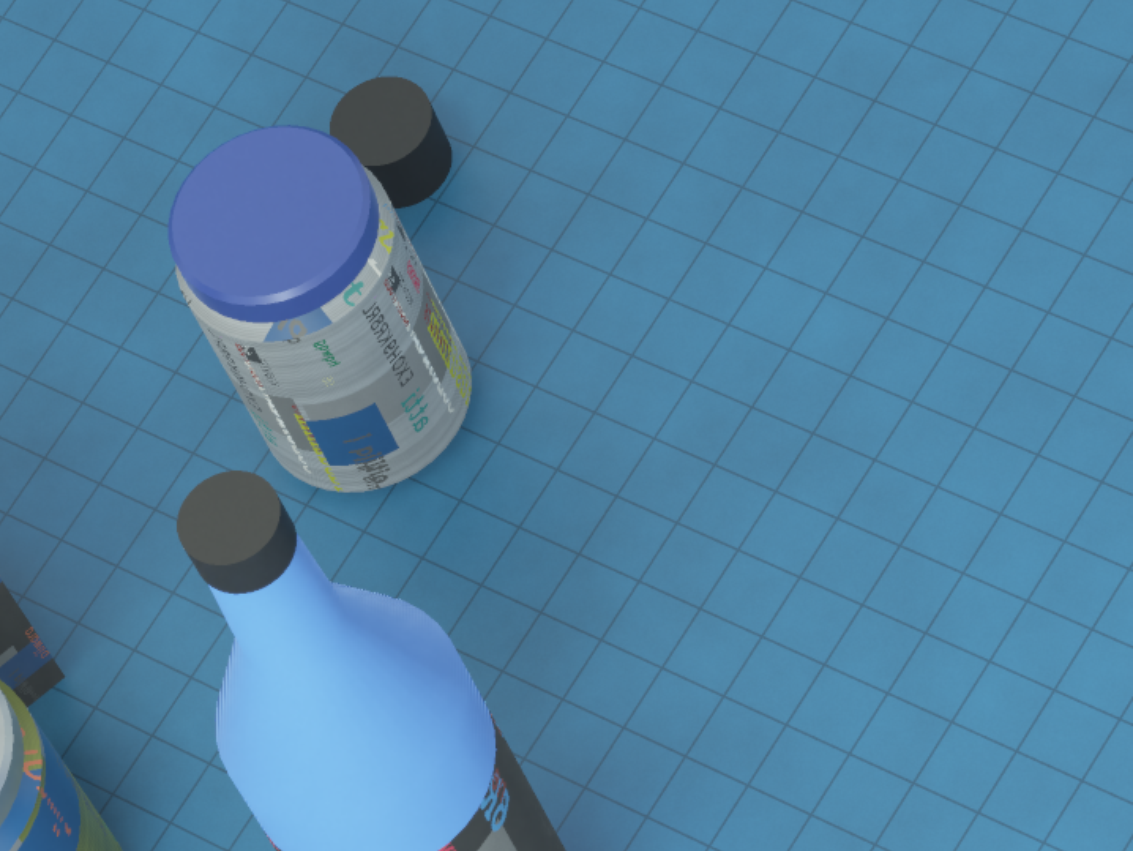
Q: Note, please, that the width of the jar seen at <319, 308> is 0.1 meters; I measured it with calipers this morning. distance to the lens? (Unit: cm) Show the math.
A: True span = 10.0 cm, as given
Edge pixels: (220, 358), (417, 259)
Span in the image = sqrt((417 - 220)^2 + (358 - 259)^2) = 220 px
Focal length: about 6320 px
Distance = focal length * true span / span in the image = 6320 * 10.0 / 220 = 287.3 cm
